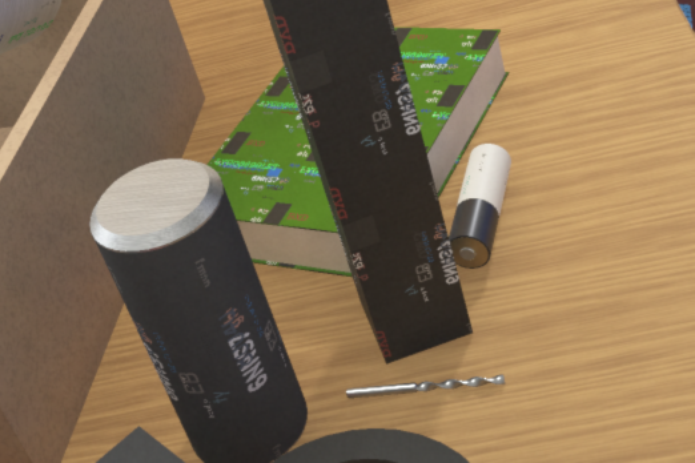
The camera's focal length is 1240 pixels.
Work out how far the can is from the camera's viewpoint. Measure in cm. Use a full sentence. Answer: Measured from the camera, the can is 46.8 cm away.
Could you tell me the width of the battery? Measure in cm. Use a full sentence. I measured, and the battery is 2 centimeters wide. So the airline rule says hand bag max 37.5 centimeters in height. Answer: In reality, the battery is 2 cm wide.
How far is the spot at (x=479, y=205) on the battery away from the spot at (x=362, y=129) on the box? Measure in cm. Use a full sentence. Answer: The Euclidean distance from the spot at (x=479, y=205) on the battery to the spot at (x=362, y=129) on the box measures 12.8 cm.
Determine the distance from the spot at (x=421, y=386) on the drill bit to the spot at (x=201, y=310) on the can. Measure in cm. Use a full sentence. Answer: The vector from the spot at (x=421, y=386) on the drill bit to the spot at (x=201, y=310) on the can has a length of 11.7 cm.
